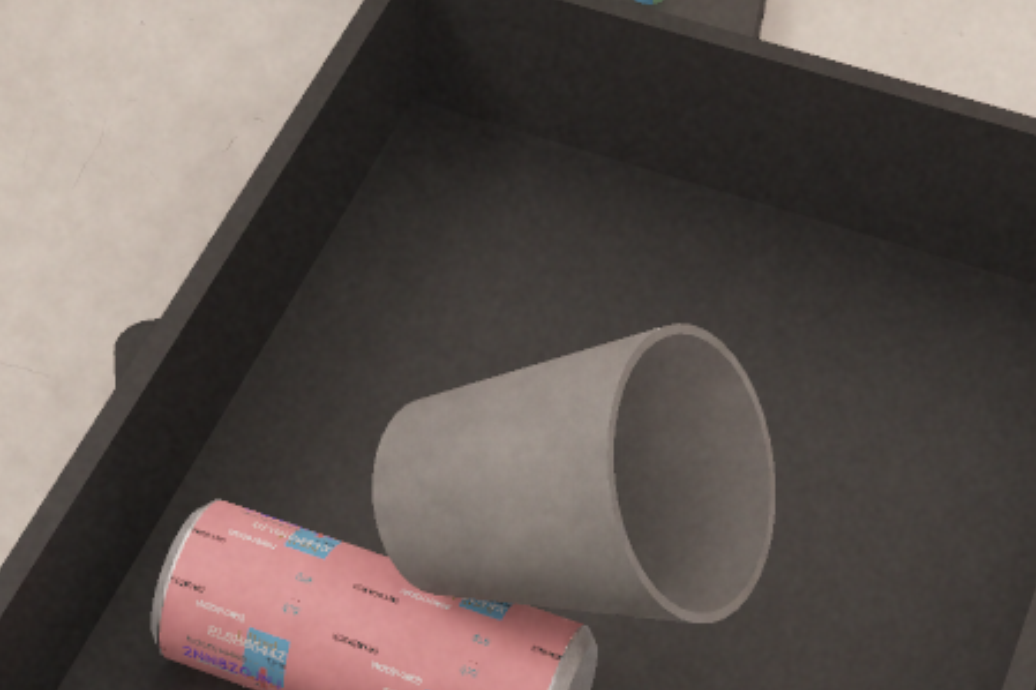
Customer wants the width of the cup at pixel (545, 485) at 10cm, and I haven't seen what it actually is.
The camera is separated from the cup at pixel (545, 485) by 85.7cm.
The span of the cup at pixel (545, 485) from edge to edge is 7.6cm.
